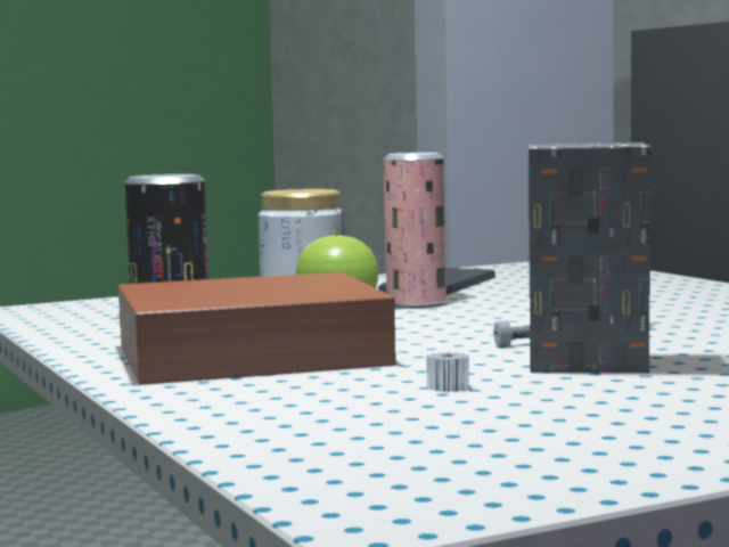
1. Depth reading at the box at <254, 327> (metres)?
approximately 0.867 m
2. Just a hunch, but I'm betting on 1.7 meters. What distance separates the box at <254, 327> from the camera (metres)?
approximately 0.867 m
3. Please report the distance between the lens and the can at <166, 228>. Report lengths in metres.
approximately 1.071 m
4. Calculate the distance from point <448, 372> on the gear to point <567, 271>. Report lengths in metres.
approximately 0.108 m
